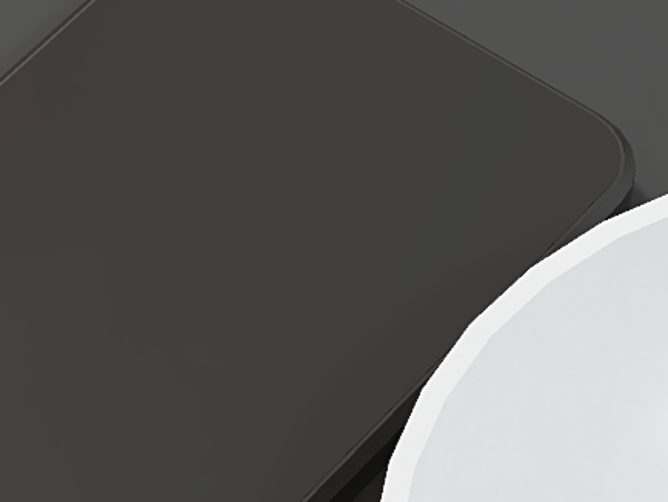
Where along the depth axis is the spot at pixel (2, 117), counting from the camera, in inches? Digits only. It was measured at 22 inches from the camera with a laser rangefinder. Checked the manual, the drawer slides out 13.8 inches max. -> 22
